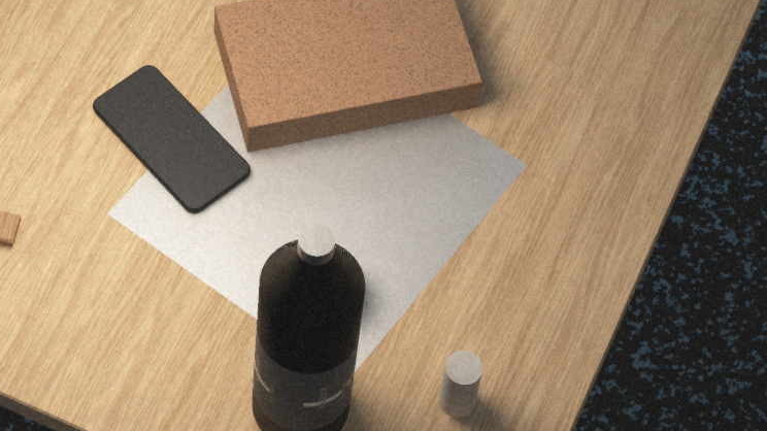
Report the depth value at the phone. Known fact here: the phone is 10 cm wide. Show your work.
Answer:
Real size = 10.0 cm (from the question)
Edge pixels: (143, 164), (198, 112)
Apparent size = √((198 - 143)² + (164 - 112)²) = 76 px
Focal length ≈ 2600 px
Distance = focal length × real size / apparent size = 2600 × 10.0 / 76 = 342.1 cm
